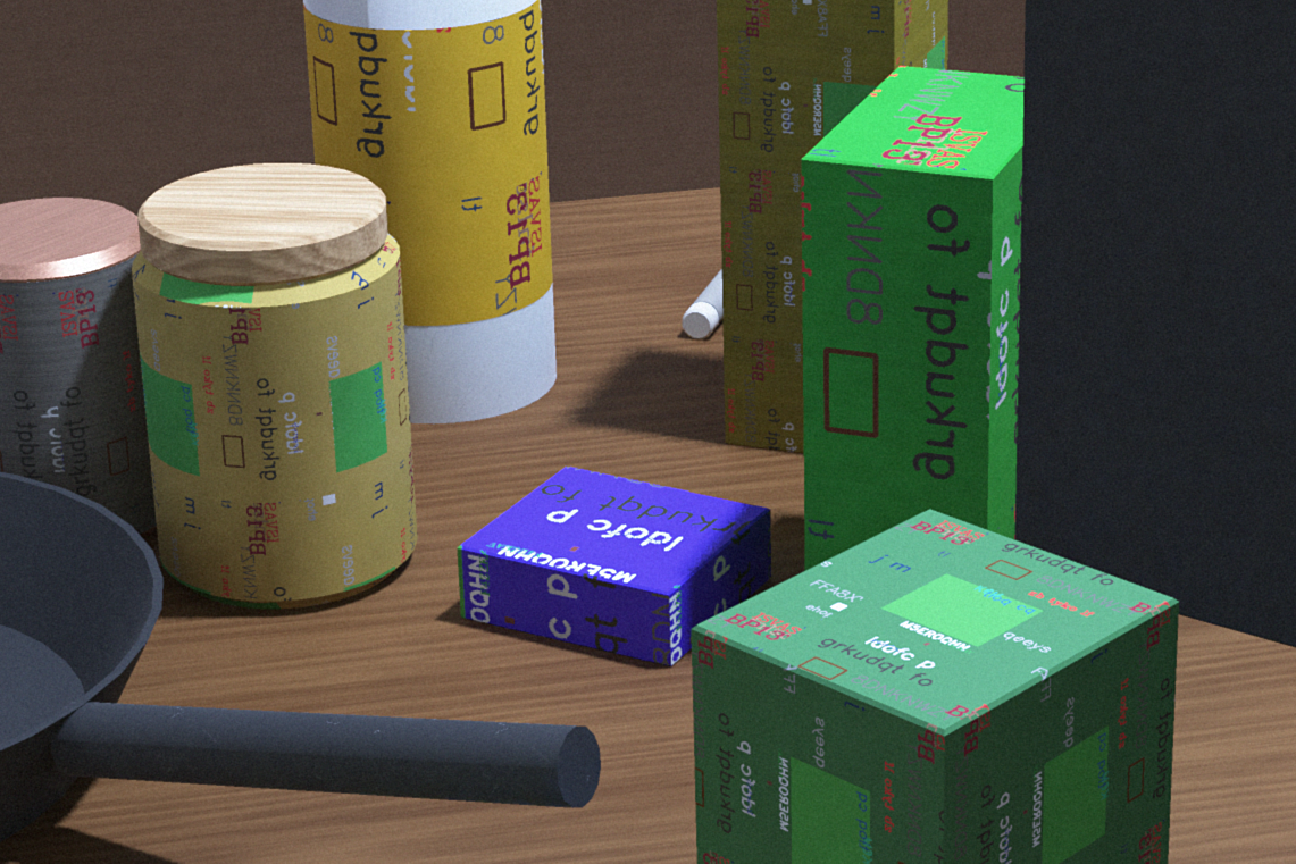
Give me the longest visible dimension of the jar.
15.1 centimeters
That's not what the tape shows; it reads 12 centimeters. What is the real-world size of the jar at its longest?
12 centimeters
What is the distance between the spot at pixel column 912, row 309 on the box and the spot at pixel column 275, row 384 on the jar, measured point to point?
16.8 centimeters
